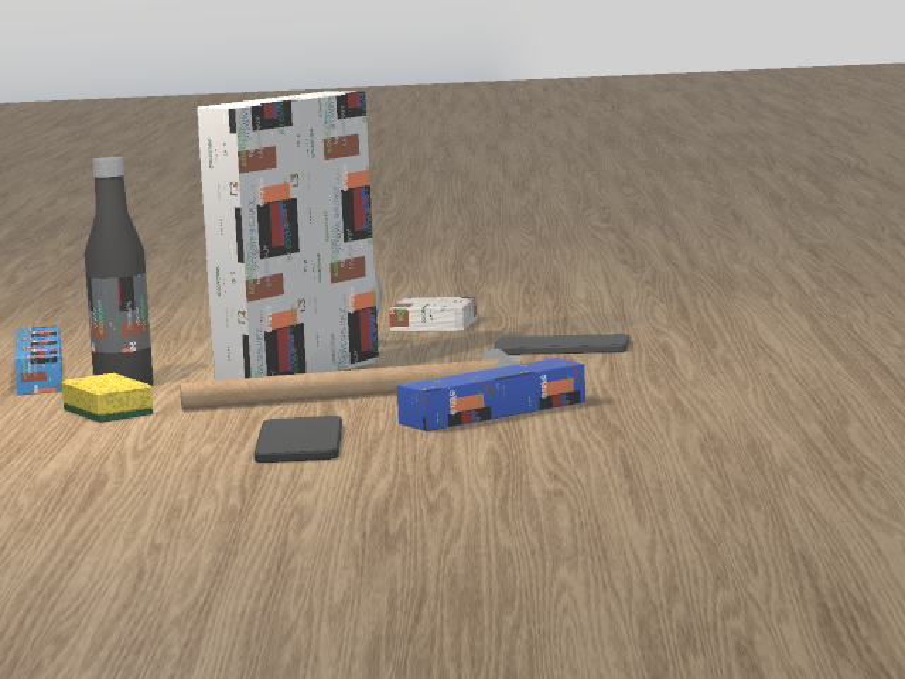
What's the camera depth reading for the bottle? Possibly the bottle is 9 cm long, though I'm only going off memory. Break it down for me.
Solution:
True size ≈ 21.7 cm
Opposite edges: (108, 157), (122, 374)
Apparent size = √((122 - 108)² + (374 - 157)²) = 217 px
Focal length ≈ 2390 px
Distance = focal length · true size / apparent size = 2390 · 21.7 / 217 = 239.0 cm
